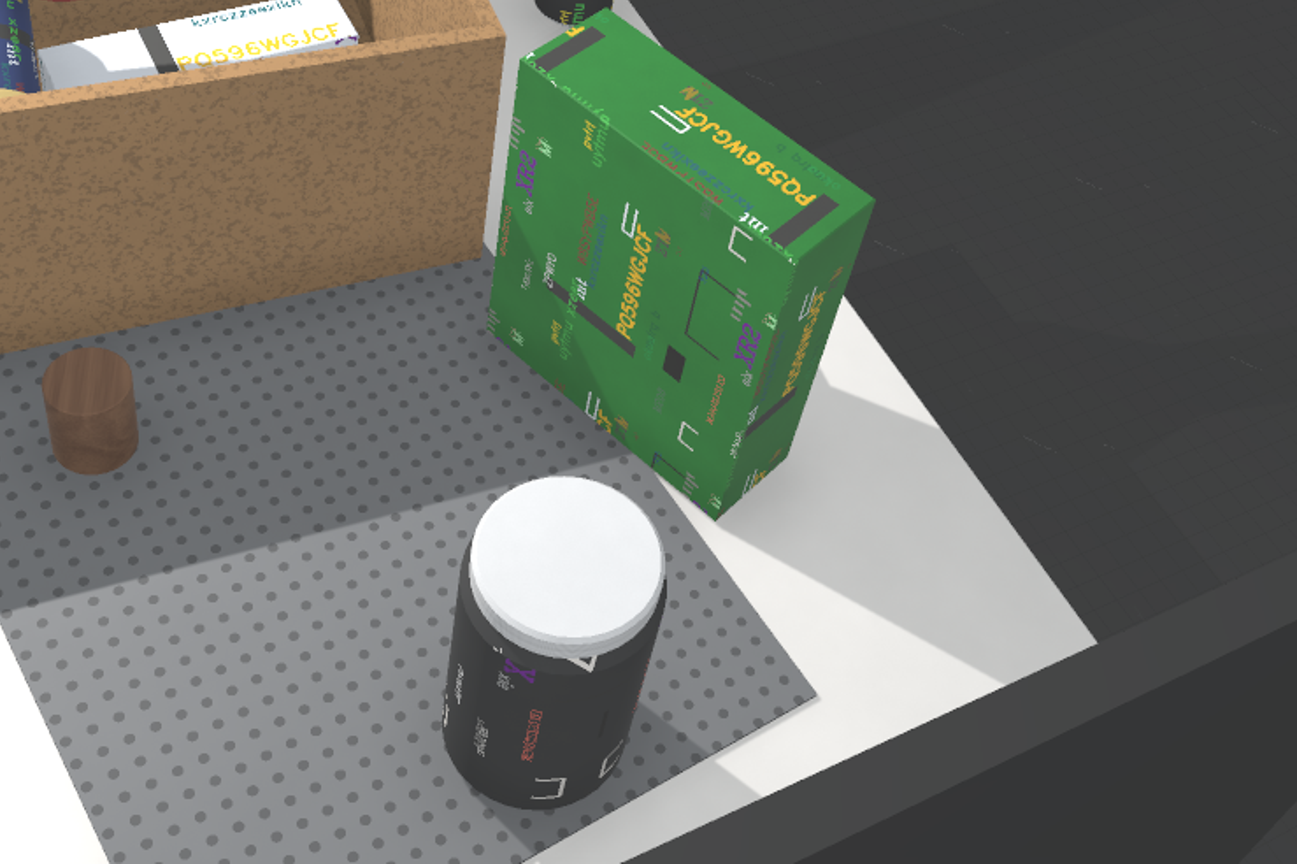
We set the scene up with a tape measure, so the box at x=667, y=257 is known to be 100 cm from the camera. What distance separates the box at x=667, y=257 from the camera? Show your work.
Depth = 100.0 cm, as given
Answer: 100.0 cm
